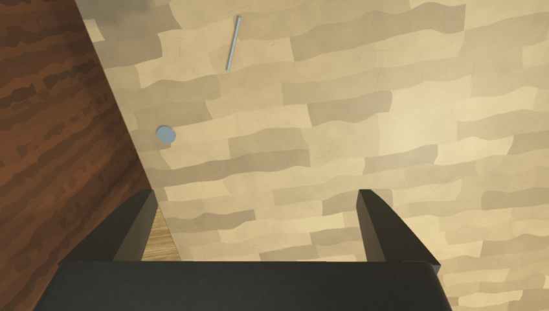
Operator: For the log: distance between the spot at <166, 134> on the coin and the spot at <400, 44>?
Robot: approximately 0.294 meters
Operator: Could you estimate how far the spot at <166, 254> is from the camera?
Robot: approximately 1.756 meters
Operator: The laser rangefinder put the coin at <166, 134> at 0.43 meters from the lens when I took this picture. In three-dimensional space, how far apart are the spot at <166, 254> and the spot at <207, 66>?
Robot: approximately 1.56 meters
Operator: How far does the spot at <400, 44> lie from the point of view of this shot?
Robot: approximately 0.373 meters
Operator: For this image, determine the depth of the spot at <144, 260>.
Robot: approximately 1.771 meters
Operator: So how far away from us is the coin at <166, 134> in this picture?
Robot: 0.43 meters
